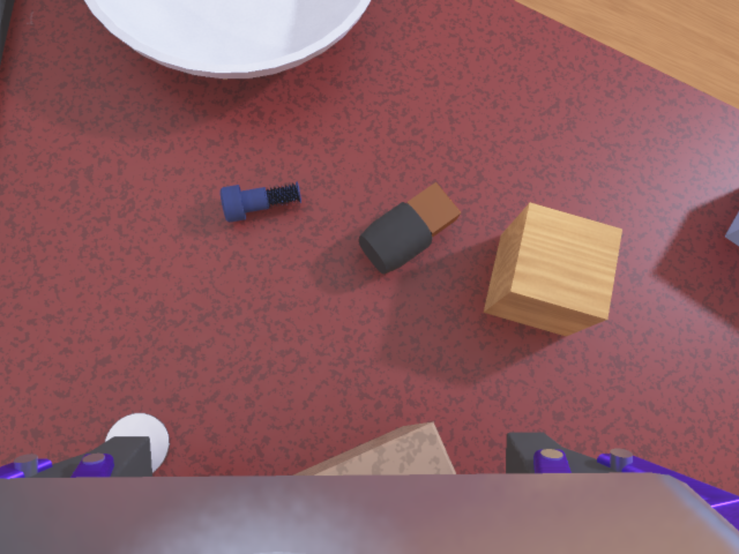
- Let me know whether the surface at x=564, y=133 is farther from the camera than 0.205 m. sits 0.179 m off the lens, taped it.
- nope
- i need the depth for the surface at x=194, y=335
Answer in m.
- 0.153 m.
